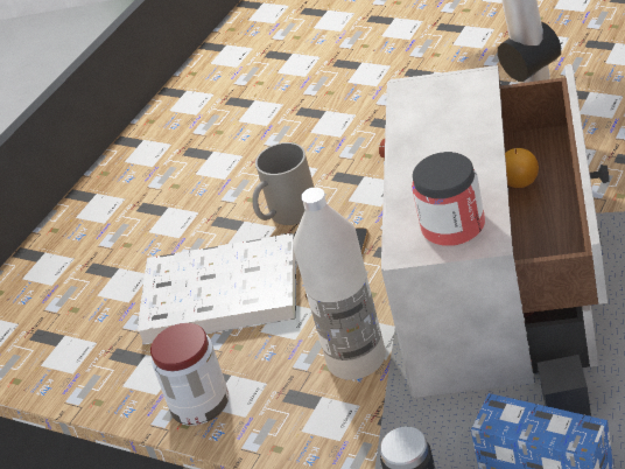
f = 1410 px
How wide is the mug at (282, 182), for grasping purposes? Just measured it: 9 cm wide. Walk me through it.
Real size = 9.0 cm (from the question)
There's nothing to calculate: the width is 9.0 cm.
